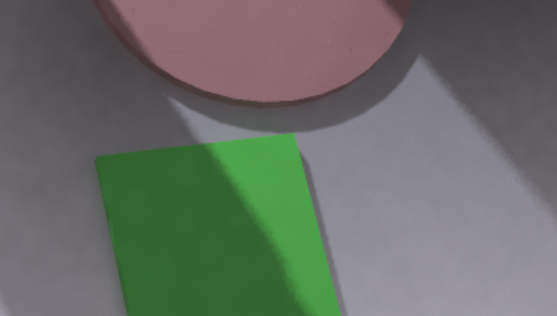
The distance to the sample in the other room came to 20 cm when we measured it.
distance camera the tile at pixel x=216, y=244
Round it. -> The depth is 51 cm.
